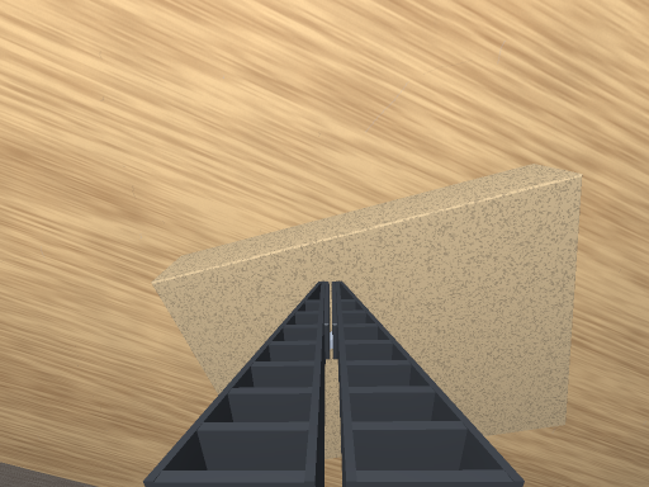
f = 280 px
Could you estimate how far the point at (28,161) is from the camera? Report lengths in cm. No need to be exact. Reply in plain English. Its depth is about 16 cm.
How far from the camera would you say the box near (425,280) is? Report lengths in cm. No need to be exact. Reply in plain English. Approximately 15 cm.
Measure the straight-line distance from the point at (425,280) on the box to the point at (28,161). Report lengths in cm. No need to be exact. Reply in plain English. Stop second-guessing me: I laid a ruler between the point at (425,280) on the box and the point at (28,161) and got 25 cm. You said it's 25 cm.
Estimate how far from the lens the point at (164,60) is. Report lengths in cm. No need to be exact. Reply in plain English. 15 cm.
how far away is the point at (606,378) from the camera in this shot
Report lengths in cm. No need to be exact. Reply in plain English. Depth: 23 cm.
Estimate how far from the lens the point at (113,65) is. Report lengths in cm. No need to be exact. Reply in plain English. 15 cm.
